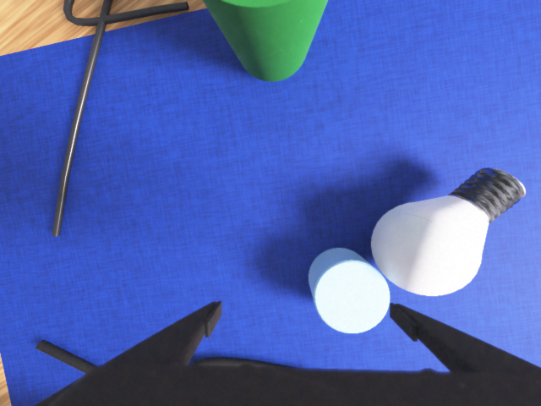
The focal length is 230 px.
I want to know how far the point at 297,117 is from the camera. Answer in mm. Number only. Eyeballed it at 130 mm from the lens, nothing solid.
167
